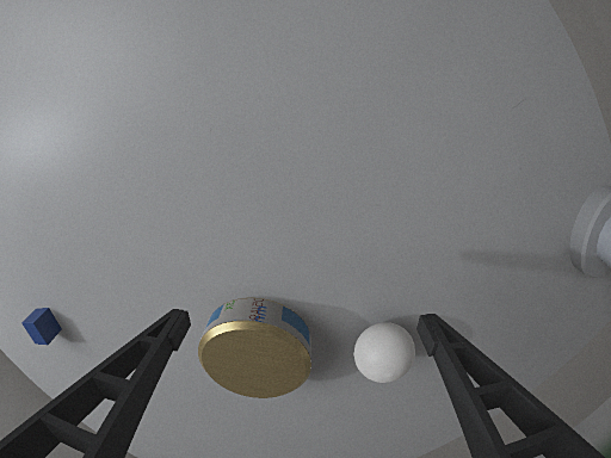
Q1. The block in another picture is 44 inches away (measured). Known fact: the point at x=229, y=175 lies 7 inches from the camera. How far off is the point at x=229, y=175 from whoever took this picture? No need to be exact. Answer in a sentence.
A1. It's 7 inches.

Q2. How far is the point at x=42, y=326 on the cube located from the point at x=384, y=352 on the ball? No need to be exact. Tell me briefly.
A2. 13 inches

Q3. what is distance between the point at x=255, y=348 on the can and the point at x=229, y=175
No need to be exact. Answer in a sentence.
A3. It comes to 5 inches.

